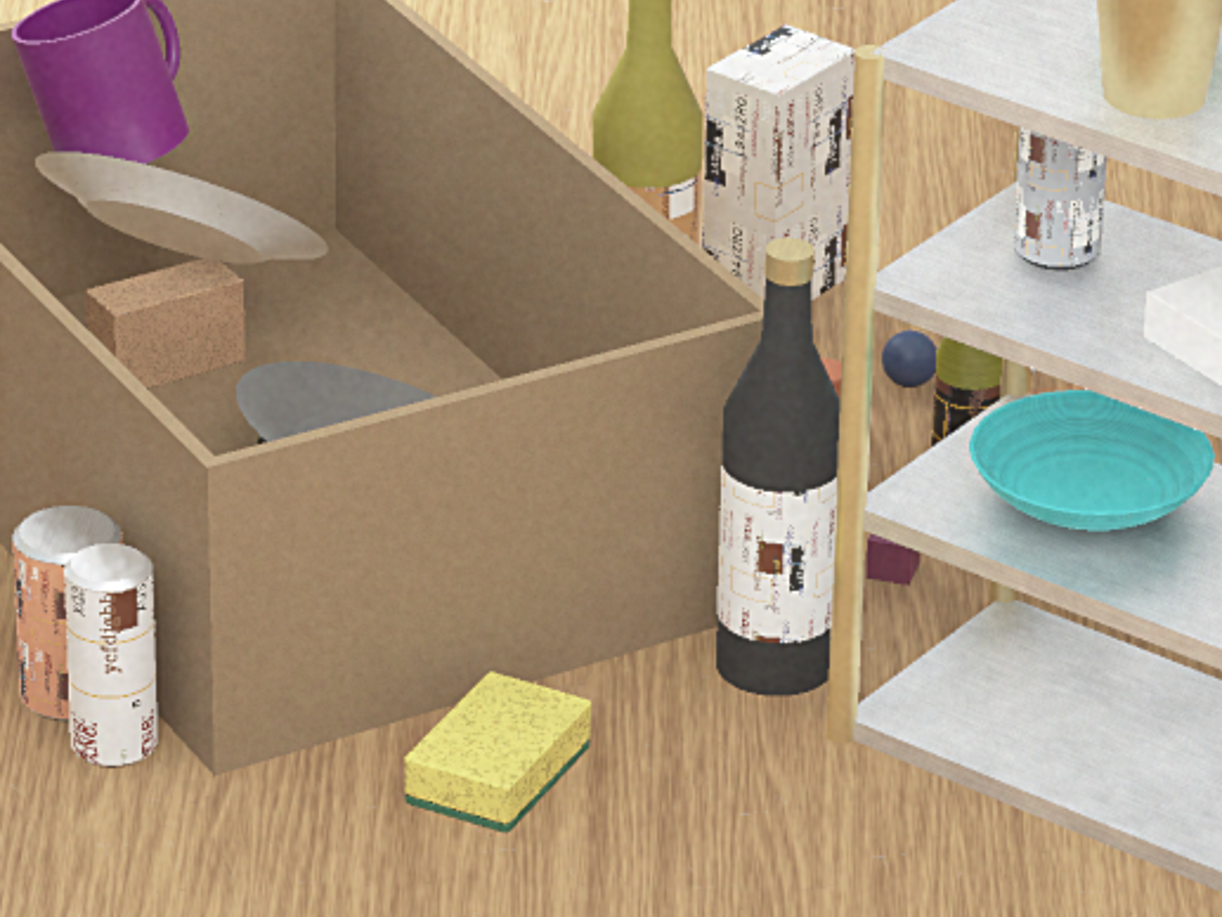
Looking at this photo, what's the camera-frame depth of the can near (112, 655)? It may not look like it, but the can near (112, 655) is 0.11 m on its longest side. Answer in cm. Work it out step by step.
Physical size ≈ 11.0 cm (given)
Opposite edges: (107, 544), (114, 766)
Apparent size = sqrt((114 - 107)^2 + (766 - 544)^2) = 222 px
Focal length ≈ 5720 px
Distance = focal length * physical size / apparent size = 5720 * 11.0 / 222 = 283.4 cm
